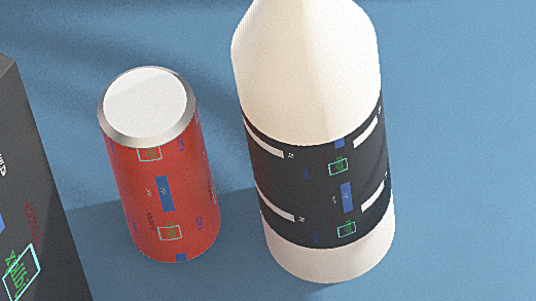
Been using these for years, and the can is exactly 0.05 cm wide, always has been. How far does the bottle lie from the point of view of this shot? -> 1.25 m
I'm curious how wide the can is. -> That 0.05 cm doesn't fit this picture. I'd estimate 0.05 m.
